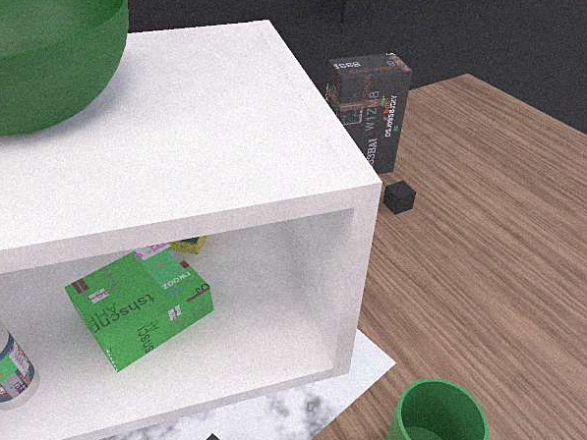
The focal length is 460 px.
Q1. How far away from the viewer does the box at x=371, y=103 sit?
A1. 25 inches

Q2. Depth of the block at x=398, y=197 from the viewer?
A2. 25 inches

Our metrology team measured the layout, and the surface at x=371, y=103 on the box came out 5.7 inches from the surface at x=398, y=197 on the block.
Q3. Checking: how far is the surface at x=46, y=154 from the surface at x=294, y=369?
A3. 12.3 inches

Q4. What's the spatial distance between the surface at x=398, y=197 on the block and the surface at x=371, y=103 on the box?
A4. 5.7 inches

